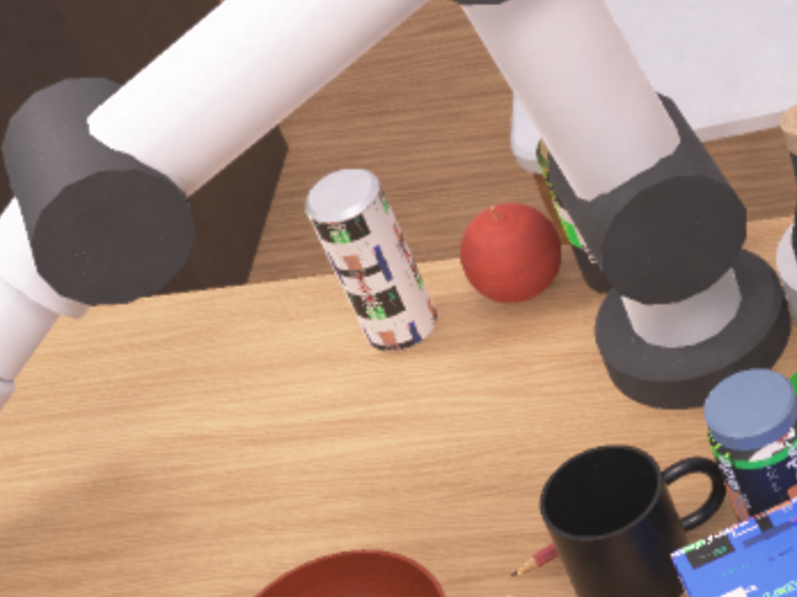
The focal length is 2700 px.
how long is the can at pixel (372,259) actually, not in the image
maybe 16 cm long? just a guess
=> 14 cm
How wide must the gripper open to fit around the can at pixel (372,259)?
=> 5 cm
